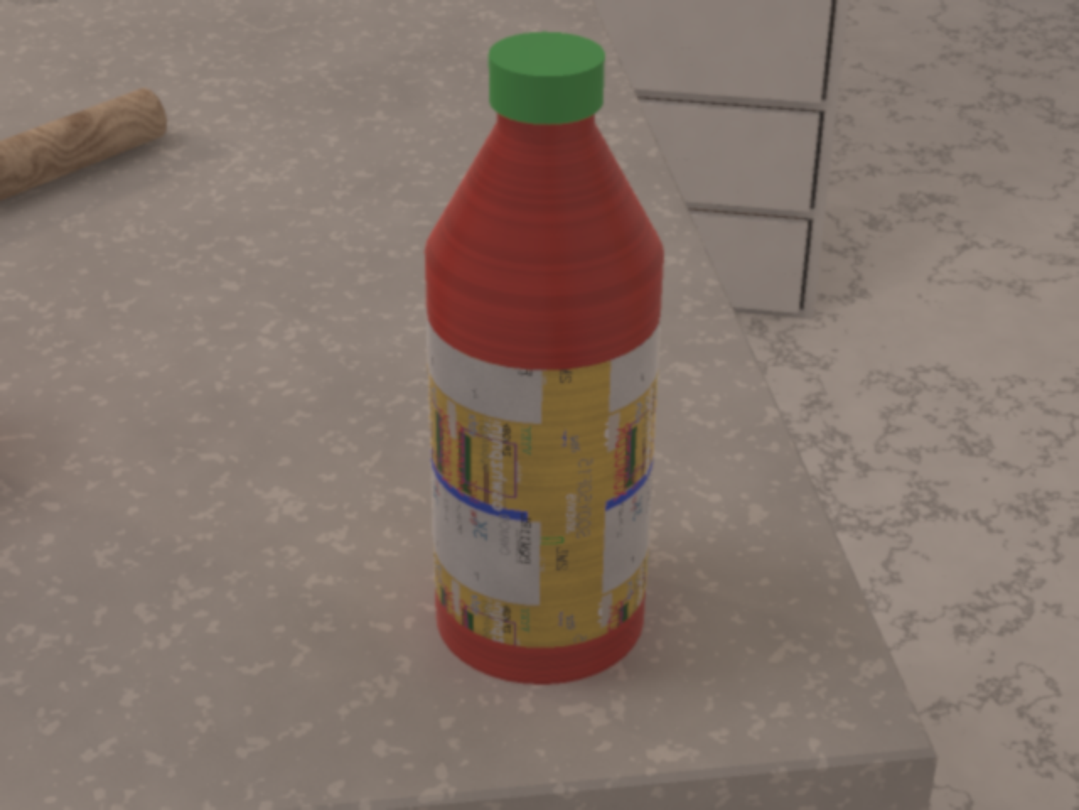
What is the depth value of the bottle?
461 millimetres
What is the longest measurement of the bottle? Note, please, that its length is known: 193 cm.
Roughly 193 millimetres. The 193 cm figure must have the wrong number or unit.
